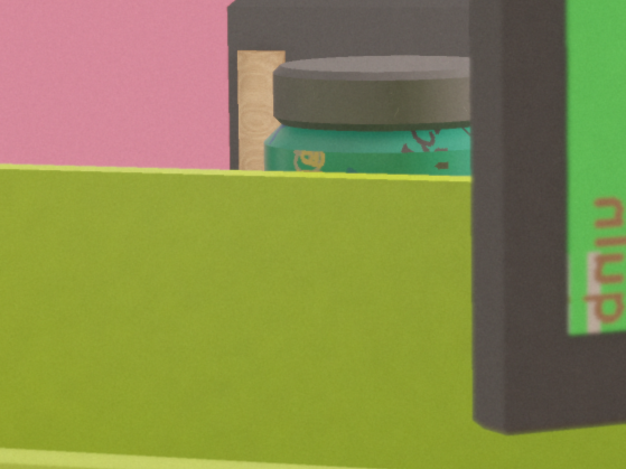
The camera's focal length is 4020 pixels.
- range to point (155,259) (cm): 100.1
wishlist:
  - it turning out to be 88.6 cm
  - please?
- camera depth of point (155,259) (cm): 100.1
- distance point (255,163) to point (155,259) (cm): 129.7
